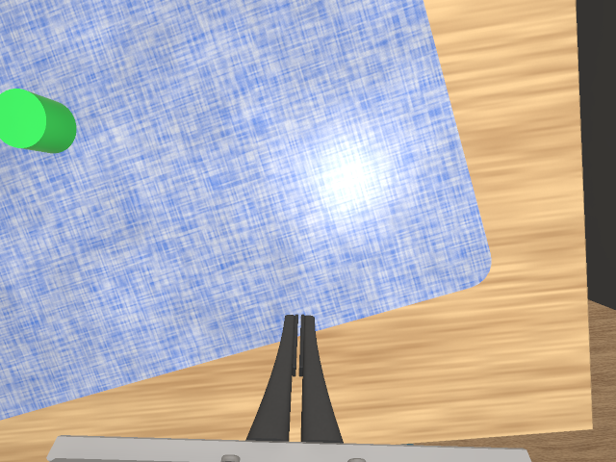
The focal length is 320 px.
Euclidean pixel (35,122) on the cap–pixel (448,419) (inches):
12.3
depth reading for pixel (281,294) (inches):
8.1
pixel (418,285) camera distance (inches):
7.9
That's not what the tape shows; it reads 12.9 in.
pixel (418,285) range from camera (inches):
12.9
